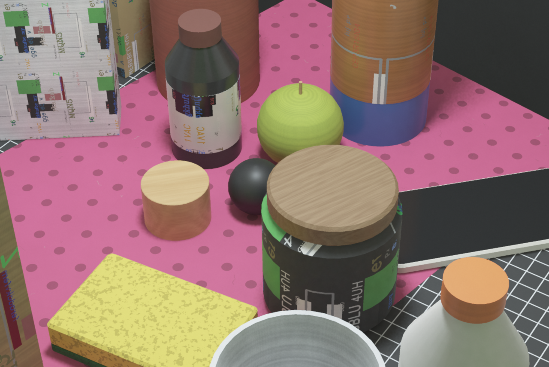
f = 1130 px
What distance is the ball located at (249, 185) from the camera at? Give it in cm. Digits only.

77

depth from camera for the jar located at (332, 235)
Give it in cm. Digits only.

64.8

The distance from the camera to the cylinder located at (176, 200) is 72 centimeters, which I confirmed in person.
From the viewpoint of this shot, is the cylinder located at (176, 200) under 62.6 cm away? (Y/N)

N.

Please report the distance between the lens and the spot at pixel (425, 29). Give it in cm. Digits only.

75.8

